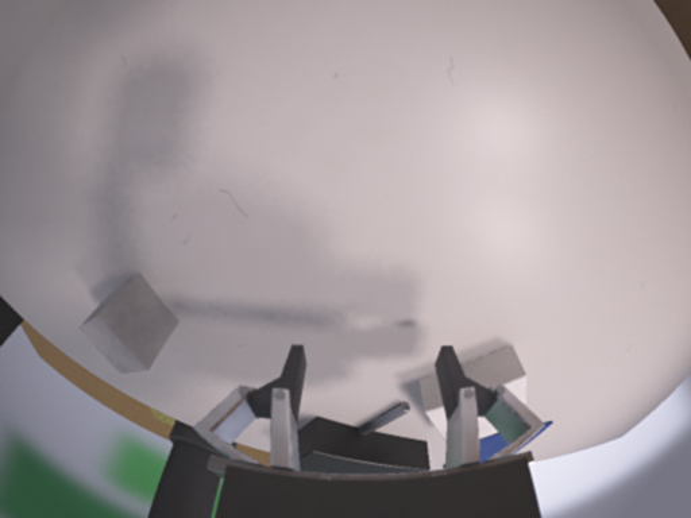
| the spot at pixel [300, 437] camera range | 8.1 inches |
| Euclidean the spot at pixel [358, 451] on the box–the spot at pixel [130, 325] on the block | 7.5 inches |
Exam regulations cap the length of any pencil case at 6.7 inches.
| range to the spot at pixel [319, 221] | 4.5 inches |
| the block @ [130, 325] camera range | 4.6 inches |
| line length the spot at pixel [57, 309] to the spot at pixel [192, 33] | 11.7 inches |
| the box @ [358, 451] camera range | 7.4 inches |
